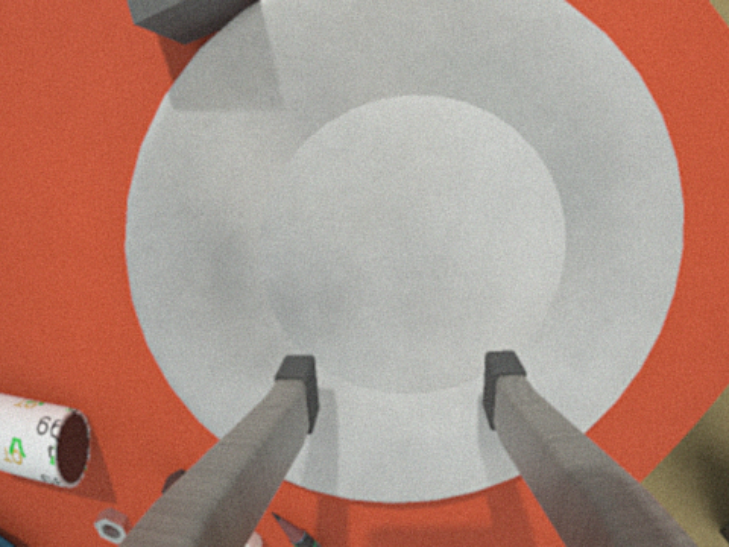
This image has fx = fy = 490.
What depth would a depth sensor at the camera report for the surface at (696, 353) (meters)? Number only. 0.187
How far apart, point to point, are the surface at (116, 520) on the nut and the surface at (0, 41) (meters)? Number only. 0.212
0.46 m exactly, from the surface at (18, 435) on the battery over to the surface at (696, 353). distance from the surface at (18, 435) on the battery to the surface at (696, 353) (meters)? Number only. 0.46
